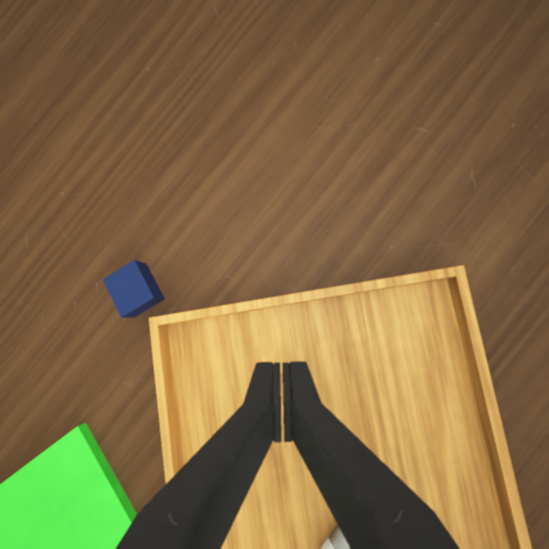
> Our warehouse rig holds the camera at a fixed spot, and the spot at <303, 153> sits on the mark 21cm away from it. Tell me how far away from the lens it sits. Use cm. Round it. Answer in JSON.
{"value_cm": 21}
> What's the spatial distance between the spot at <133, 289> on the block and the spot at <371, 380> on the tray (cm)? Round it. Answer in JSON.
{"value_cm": 14}
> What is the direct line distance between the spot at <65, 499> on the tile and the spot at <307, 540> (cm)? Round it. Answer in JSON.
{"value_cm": 14}
